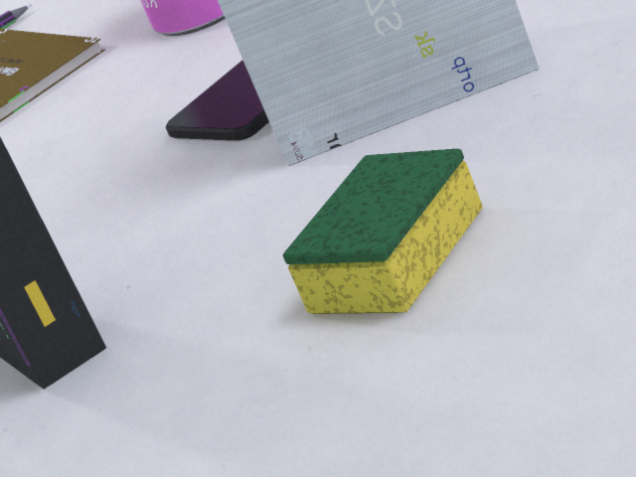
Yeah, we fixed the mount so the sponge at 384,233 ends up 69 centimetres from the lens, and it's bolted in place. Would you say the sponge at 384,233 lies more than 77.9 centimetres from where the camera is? No.
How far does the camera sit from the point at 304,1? 80.3 centimetres.
